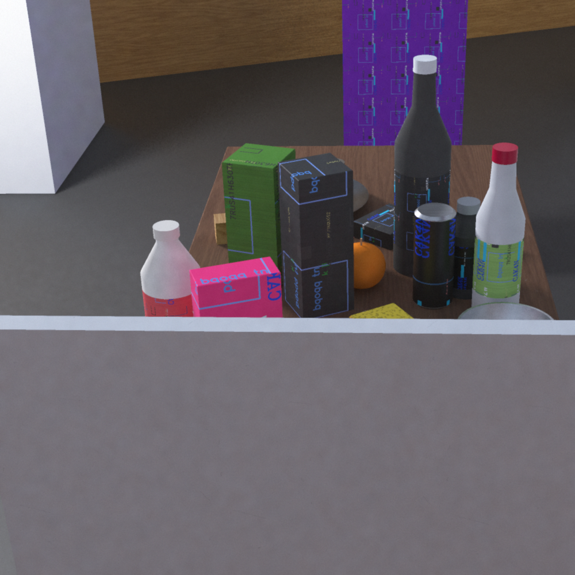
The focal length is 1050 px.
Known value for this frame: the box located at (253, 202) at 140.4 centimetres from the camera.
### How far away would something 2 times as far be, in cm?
280.8 cm

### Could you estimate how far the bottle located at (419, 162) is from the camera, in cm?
about 138.9 cm

